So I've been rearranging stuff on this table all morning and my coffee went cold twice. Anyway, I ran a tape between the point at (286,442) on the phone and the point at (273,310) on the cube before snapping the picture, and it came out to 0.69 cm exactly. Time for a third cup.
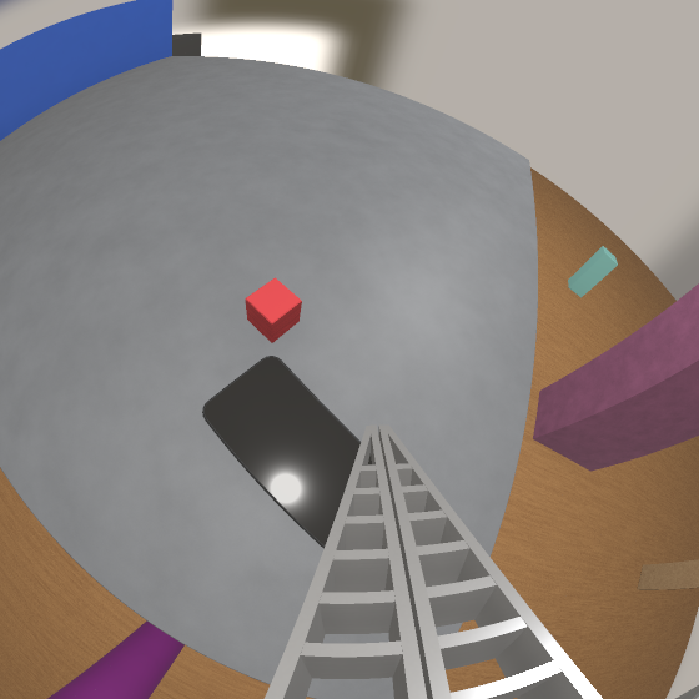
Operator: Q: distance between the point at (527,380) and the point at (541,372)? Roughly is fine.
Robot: 150 cm
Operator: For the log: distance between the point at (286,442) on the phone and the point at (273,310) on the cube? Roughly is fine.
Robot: Roughly 10 cm. The 0.69 cm figure must have the wrong number or unit.
